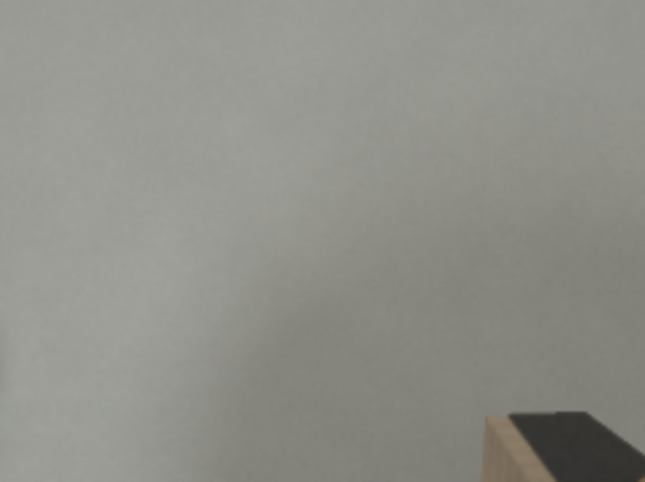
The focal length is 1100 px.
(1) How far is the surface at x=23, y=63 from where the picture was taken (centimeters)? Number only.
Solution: 36
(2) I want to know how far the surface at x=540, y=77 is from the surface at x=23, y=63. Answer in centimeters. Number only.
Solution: 16.5
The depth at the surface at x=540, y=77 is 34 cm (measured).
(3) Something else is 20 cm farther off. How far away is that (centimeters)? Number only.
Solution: 54
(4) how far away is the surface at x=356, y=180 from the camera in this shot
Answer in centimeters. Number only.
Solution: 32.5
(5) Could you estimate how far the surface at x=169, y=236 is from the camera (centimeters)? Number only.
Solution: 31.9
